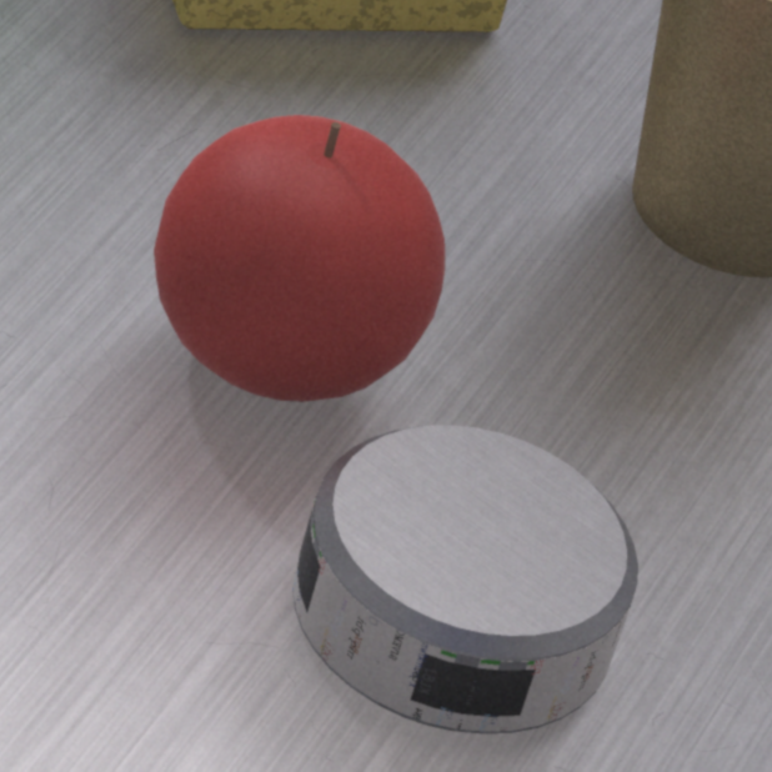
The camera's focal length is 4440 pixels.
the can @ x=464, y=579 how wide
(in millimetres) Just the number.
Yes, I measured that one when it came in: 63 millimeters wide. 63
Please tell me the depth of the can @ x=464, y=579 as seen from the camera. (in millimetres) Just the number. 844
